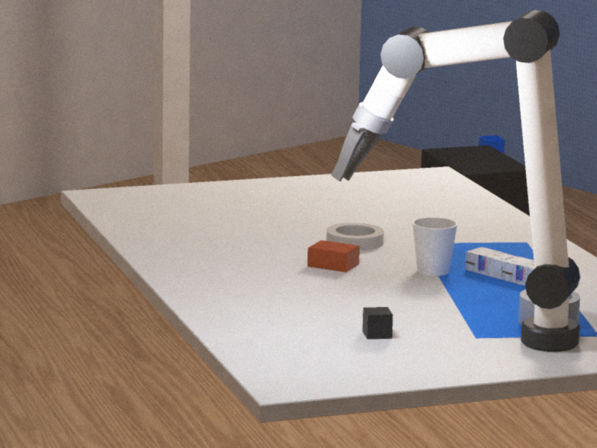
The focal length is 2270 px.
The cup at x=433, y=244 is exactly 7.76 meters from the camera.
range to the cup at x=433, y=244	7.76 meters
